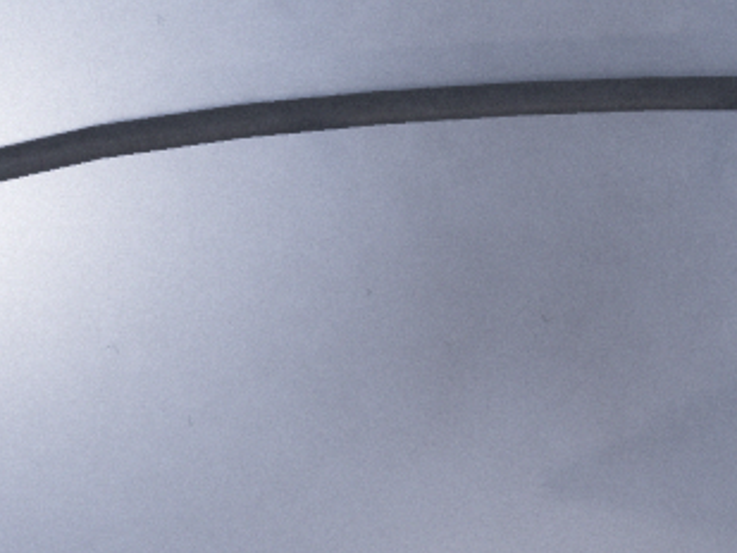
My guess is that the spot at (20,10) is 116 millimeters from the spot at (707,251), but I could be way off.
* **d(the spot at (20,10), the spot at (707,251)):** 128 millimeters
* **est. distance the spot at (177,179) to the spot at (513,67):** 64 millimeters
